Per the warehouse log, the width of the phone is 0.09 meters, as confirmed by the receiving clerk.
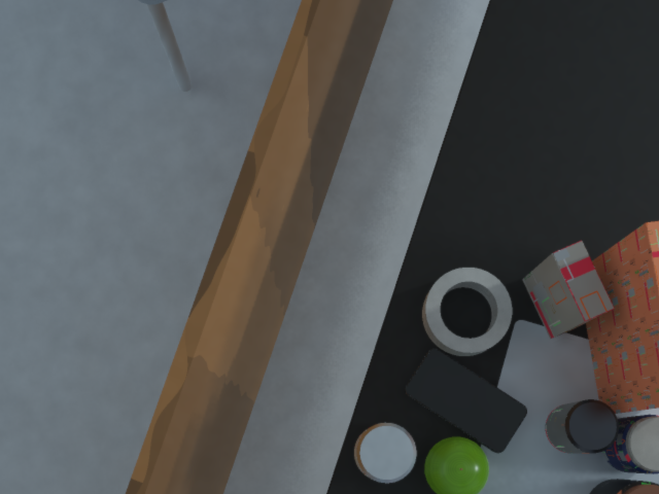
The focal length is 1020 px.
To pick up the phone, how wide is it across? 0.09 meters
